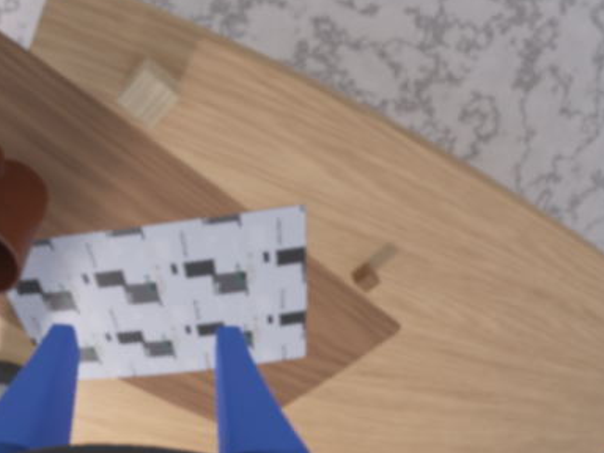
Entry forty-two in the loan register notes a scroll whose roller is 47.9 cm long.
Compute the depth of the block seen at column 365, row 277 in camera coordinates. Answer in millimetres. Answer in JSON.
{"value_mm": 479}
